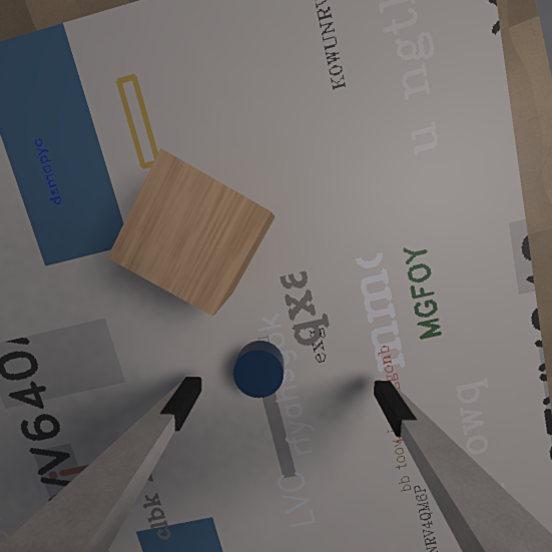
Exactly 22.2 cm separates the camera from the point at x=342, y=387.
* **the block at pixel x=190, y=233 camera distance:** 15.3 cm.
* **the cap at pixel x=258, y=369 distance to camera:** 20.3 cm.
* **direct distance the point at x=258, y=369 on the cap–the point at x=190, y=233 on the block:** 9.8 cm.
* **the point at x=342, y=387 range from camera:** 22.2 cm.
